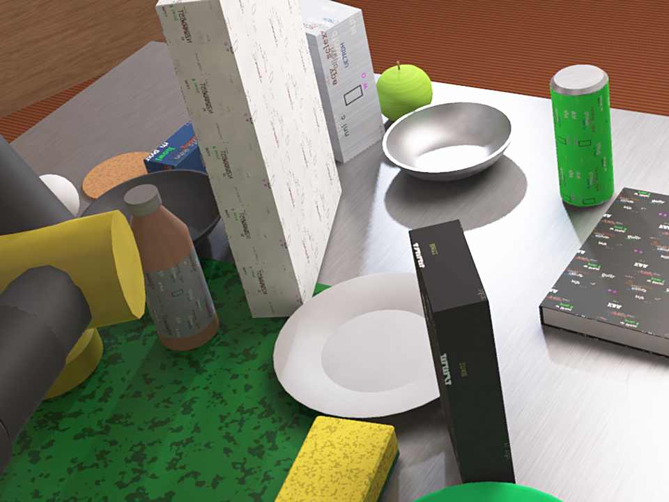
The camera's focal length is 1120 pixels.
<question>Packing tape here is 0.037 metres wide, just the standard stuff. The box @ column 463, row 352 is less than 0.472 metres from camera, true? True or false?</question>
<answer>False</answer>
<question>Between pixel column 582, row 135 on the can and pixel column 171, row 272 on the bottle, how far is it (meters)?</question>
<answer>0.402 metres</answer>
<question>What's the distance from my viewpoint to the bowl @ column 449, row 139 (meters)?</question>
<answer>1.237 metres</answer>
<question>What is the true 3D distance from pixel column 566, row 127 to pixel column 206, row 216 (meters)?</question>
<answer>0.393 metres</answer>
